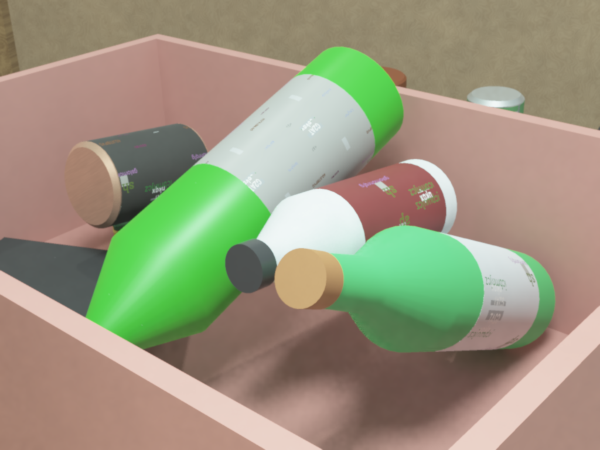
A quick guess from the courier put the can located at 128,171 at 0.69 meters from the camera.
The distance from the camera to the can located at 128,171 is 0.72 meters.
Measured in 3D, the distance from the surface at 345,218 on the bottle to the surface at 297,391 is 0.16 meters.
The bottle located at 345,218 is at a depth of 0.55 meters.
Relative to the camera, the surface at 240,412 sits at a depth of 0.36 meters.
